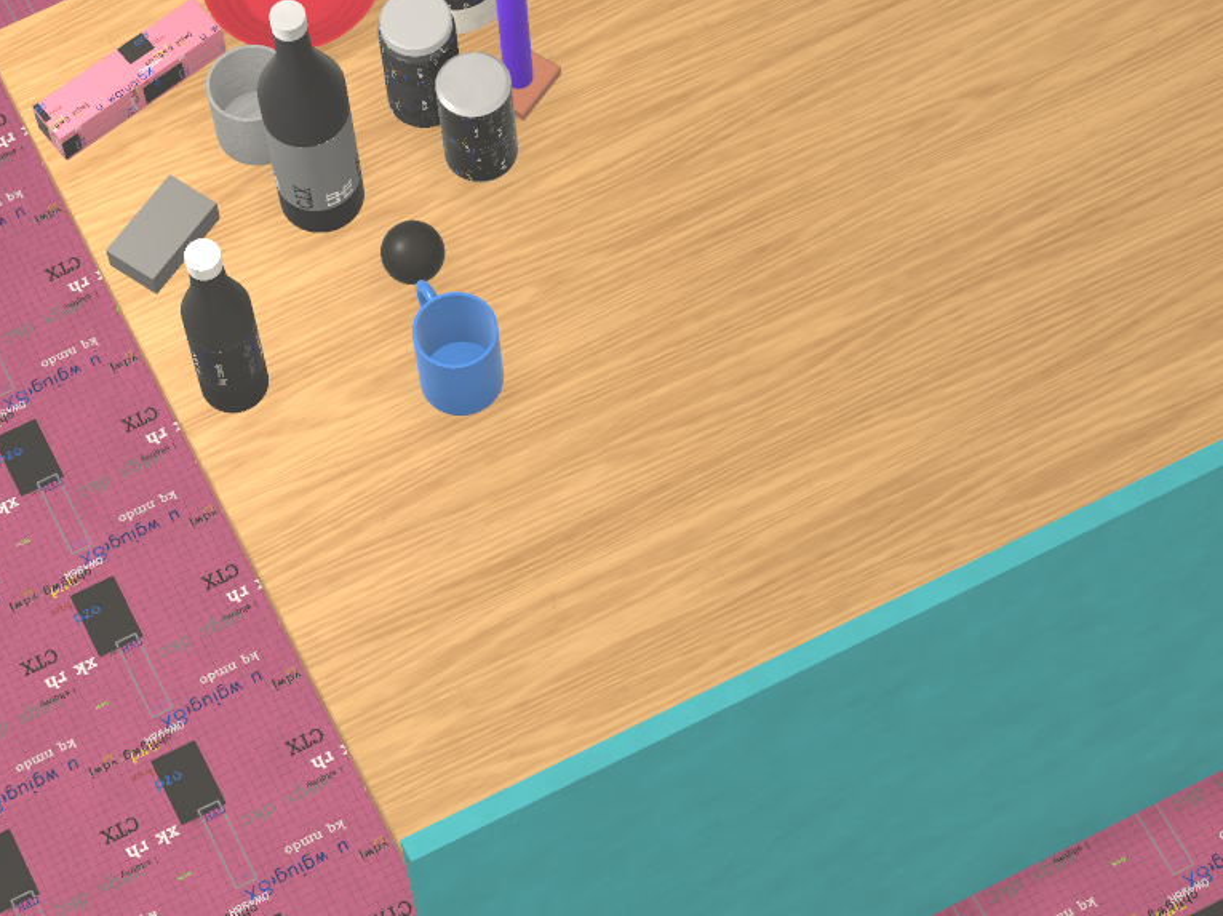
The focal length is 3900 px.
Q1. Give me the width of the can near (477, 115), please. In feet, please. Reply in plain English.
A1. Somewhere near 0.2ft.

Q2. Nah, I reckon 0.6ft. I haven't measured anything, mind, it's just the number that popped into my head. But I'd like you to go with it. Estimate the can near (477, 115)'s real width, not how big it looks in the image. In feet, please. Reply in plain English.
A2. Approximately 0.2ft.

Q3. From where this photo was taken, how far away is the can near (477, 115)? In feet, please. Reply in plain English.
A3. That's 11ft.

